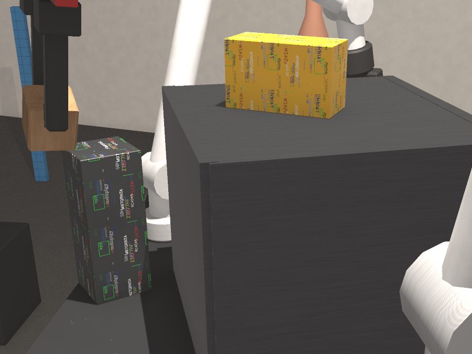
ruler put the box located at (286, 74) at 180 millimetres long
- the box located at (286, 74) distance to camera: 986 millimetres
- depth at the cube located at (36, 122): 567 millimetres
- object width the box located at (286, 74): 113 millimetres
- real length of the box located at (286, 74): 180 millimetres
